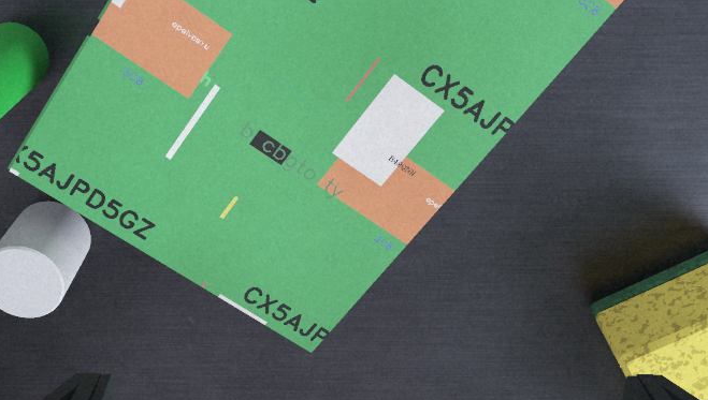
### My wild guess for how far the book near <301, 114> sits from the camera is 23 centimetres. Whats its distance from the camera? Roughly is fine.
26 centimetres

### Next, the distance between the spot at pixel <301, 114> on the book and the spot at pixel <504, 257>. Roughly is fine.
10 centimetres

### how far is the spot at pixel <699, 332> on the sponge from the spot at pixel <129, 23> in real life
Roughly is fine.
21 centimetres

